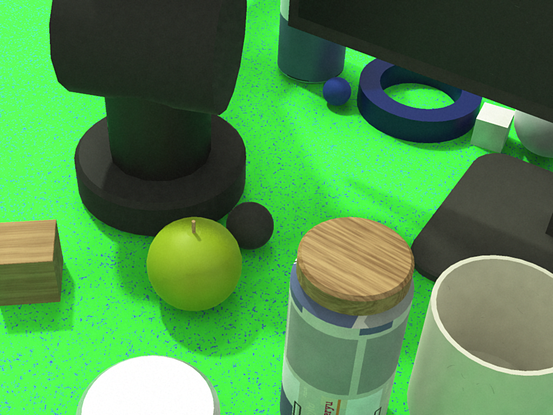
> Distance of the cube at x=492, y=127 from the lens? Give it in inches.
29.2 inches
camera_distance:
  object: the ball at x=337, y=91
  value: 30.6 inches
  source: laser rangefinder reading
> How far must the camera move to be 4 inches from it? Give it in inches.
26.6 inches
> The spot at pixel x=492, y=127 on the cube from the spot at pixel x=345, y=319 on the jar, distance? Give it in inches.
14.4 inches
